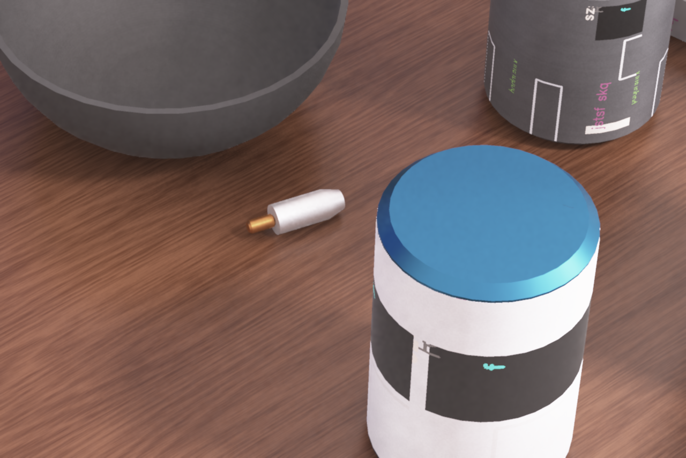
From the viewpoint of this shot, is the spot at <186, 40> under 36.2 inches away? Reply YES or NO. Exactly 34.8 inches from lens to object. YES
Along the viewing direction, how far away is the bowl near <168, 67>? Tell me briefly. The distance from the camera to the bowl near <168, 67> is 34.4 inches.
